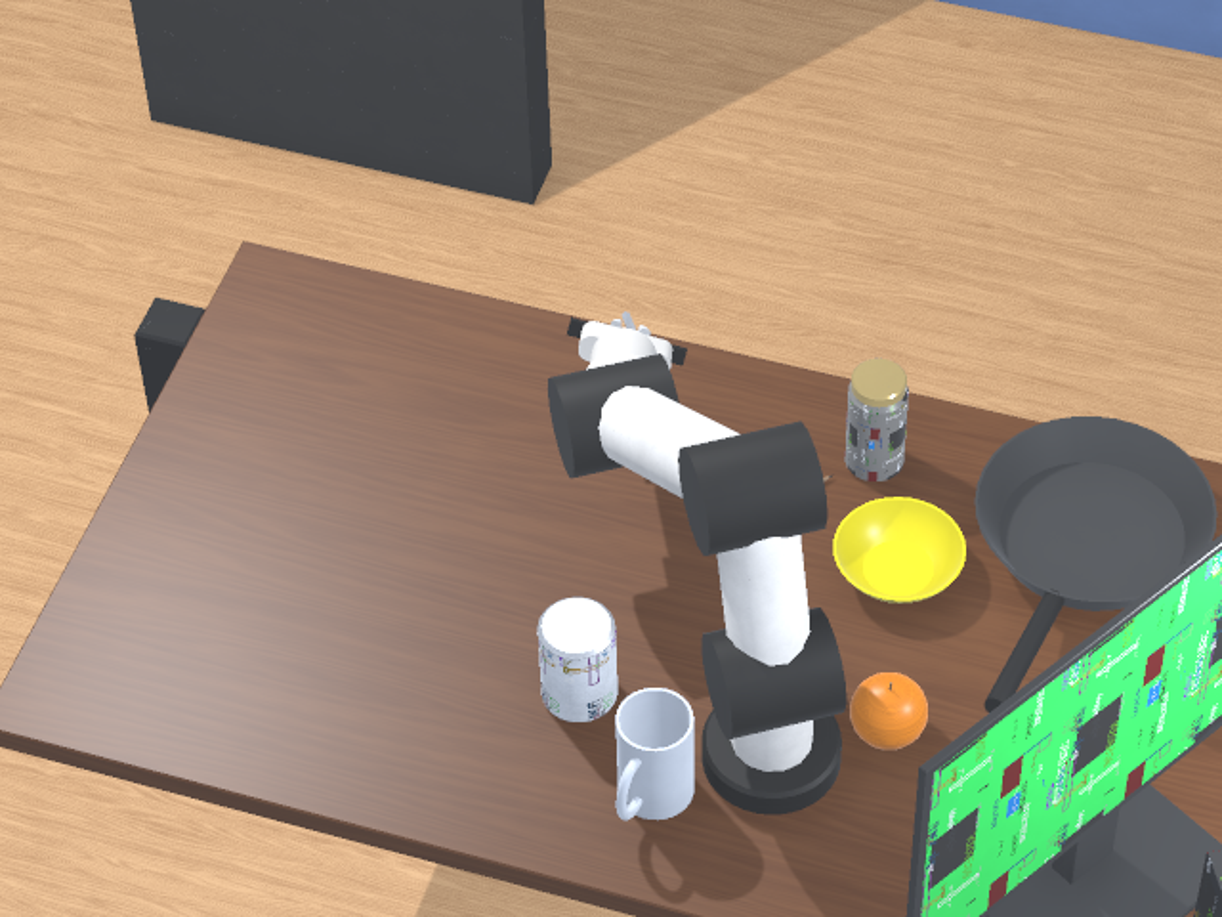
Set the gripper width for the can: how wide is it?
I'd say 0.2 feet.
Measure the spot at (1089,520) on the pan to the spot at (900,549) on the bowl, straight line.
Roughly 0.6 feet.
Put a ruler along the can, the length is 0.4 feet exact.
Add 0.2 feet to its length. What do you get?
That would be 0.6 feet.
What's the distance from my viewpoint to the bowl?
The depth is 11 feet.
